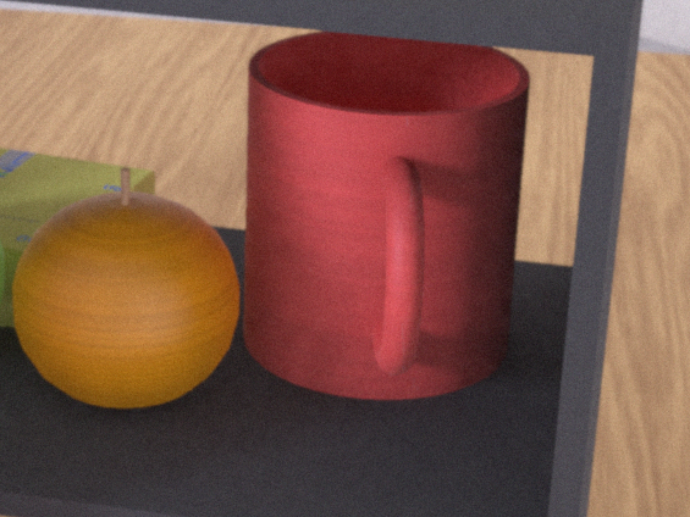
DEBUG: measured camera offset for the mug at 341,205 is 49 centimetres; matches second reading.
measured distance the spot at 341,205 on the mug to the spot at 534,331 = 9.7 centimetres
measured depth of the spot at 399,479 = 47.2 centimetres
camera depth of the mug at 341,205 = 49 centimetres
